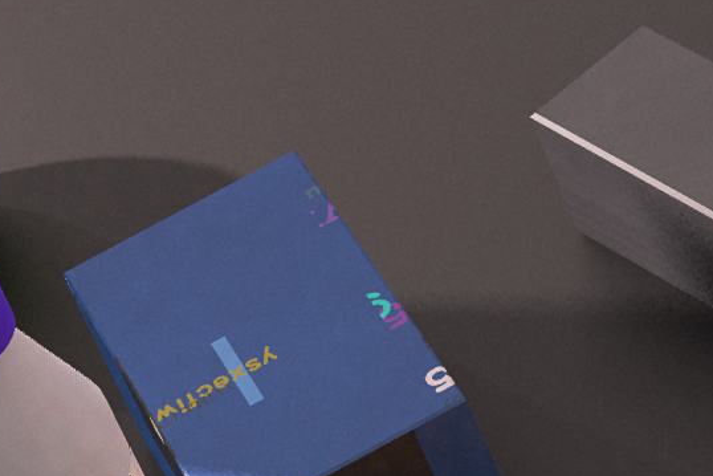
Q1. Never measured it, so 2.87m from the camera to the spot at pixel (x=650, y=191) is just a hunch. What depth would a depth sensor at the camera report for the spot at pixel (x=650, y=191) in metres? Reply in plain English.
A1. Looks like 1.62m.

